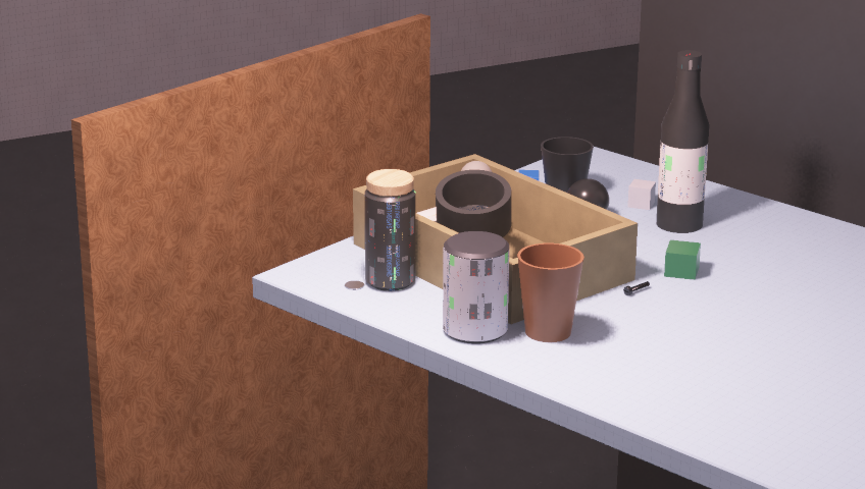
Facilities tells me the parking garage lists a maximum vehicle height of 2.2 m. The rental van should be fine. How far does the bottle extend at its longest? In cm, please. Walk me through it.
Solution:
Distance ≈ 242.6 cm
Opposite edges: (679, 233), (689, 49)
Size in the image = √((689 − 679)² + (233 − 49)²) = 184 px
Focal length ≈ 1920 px
Real size = distance × size in the image ÷ focal length = 242.6 × 184 ÷ 1920 = 23.2 cm
